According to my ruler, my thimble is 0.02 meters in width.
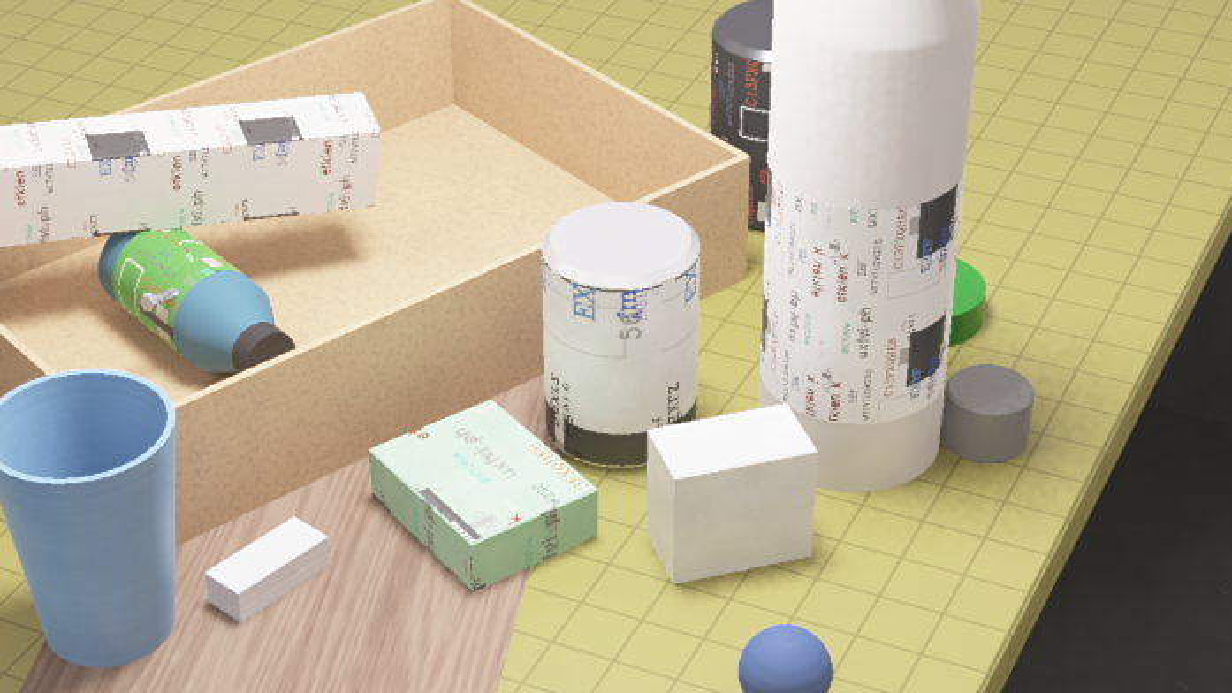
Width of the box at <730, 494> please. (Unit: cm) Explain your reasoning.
Depth ≈ 109.2 cm
Endpoints: (648, 509), (815, 477)
Size in the image = √((815 − 648)² + (509 − 477)²) = 170 px
Focal length ≈ 2440 px
Real size = depth × size in the image / focal length = 109.2 × 170 / 2440 = 7.6 cm
